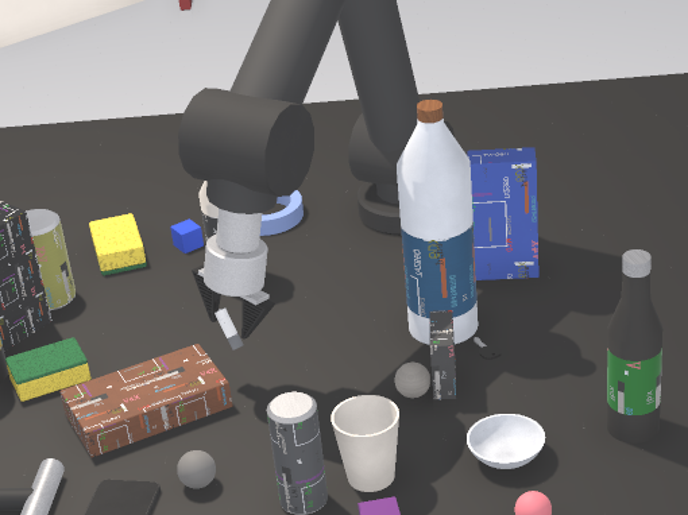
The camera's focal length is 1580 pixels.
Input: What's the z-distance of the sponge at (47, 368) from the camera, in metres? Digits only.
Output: 1.92
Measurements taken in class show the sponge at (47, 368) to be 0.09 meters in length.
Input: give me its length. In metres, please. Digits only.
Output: 0.09
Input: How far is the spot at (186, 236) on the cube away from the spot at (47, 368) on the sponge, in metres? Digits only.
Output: 0.32
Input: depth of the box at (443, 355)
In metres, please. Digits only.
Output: 1.79
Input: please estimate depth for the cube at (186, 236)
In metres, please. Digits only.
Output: 2.11
